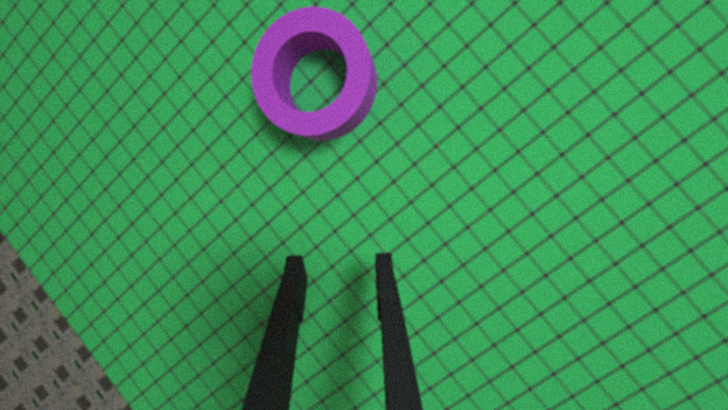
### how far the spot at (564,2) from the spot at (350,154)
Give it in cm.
10.6

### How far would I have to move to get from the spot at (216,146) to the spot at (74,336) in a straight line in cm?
173.8

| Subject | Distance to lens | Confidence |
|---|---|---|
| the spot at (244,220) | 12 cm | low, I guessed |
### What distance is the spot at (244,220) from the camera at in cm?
16.9

